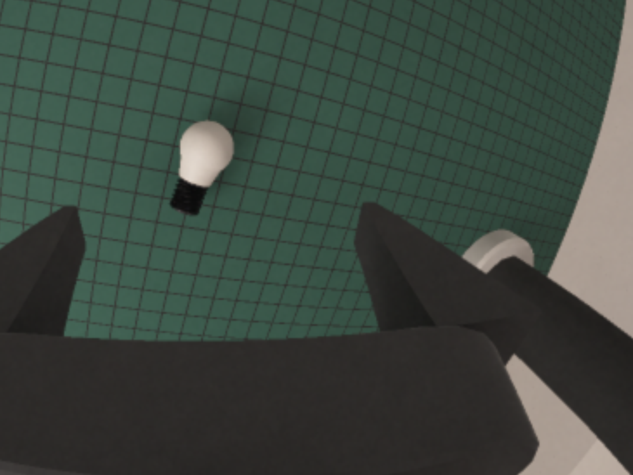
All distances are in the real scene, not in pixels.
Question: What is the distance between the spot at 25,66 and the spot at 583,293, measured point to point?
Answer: Straight line: 2339 millimetres.

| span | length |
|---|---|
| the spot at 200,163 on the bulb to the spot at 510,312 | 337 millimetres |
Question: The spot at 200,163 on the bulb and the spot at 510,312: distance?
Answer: Straight line: 337 millimetres.

